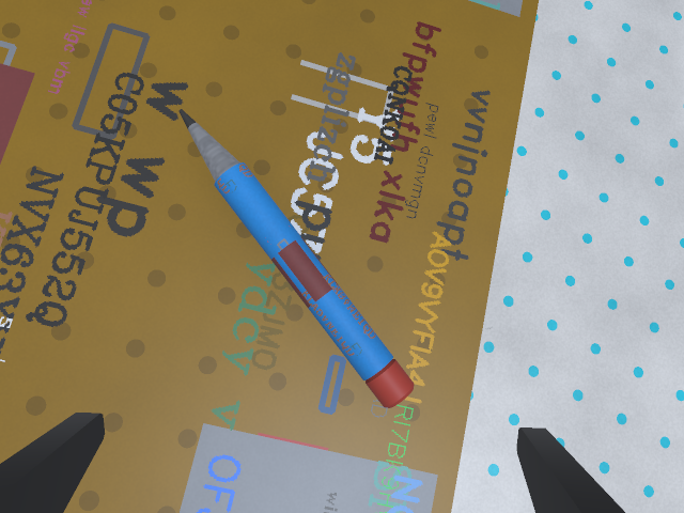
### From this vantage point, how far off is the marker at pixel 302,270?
~16.6 centimetres

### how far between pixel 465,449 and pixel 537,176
~9.1 centimetres

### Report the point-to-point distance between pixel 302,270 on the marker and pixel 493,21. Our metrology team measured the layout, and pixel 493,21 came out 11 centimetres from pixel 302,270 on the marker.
11 centimetres

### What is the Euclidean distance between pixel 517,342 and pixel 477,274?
~2.4 centimetres

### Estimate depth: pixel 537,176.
~19.1 centimetres

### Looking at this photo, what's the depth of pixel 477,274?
~18.1 centimetres

